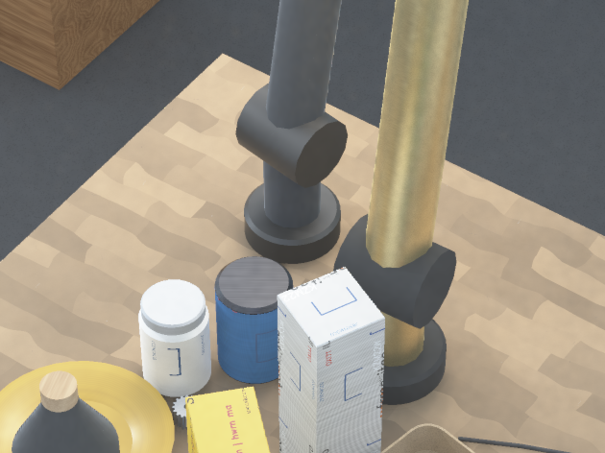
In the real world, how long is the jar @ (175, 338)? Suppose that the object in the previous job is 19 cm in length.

12 cm.

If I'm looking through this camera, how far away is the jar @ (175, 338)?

231 cm.

